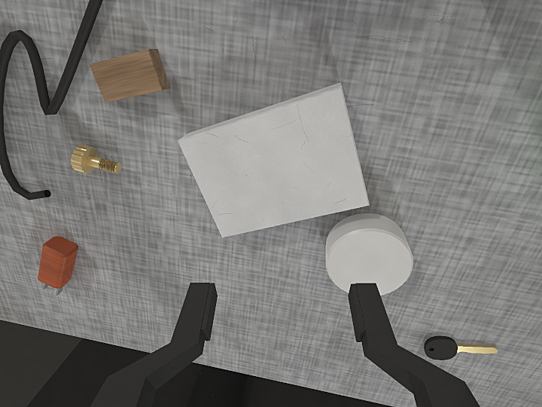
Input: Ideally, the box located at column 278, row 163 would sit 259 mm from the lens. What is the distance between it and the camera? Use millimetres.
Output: approximately 190 mm
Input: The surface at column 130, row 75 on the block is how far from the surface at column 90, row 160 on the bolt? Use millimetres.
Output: approximately 69 mm
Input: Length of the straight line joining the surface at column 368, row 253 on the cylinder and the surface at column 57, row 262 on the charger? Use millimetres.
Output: approximately 246 mm
